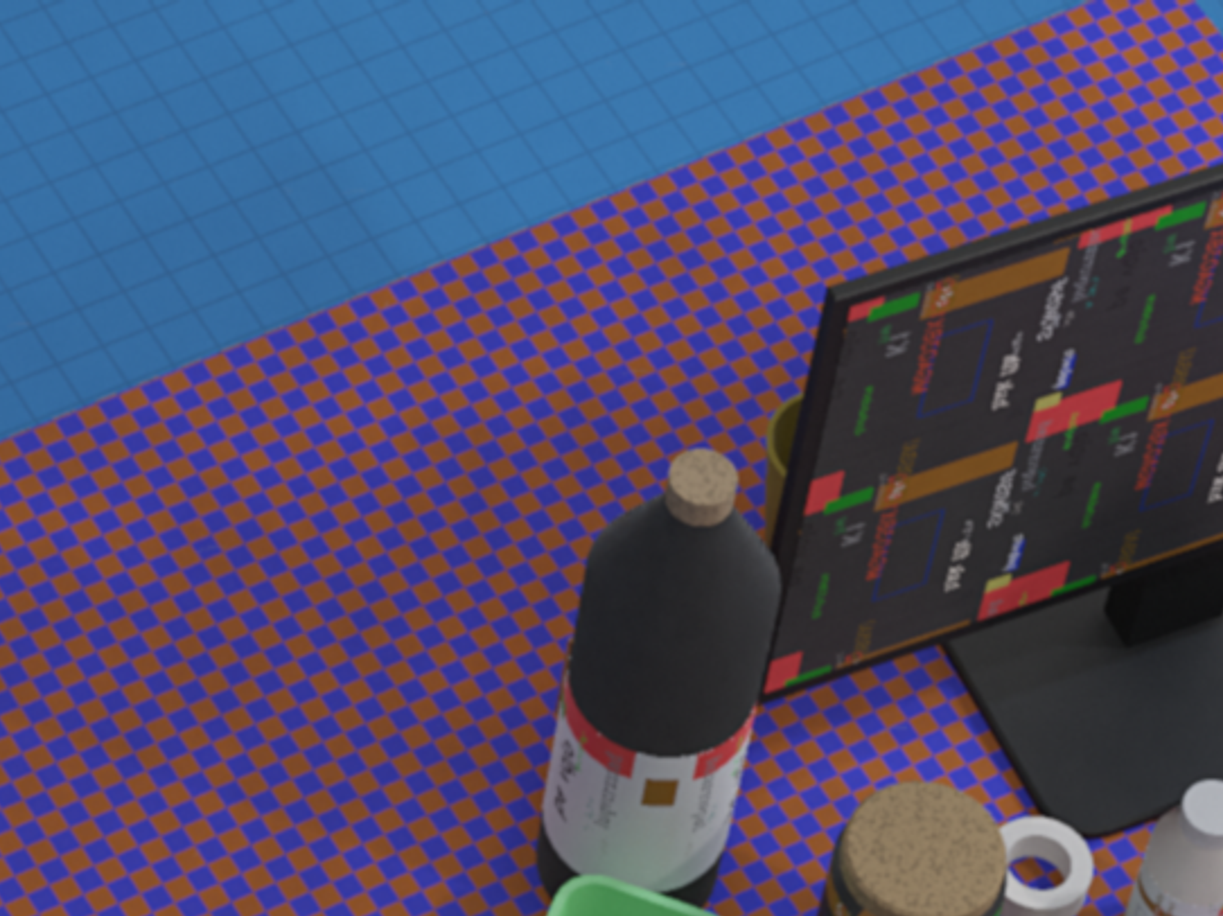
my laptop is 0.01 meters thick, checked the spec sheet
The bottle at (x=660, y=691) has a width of 0.09 meters.
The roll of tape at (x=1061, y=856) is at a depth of 2.97 meters.
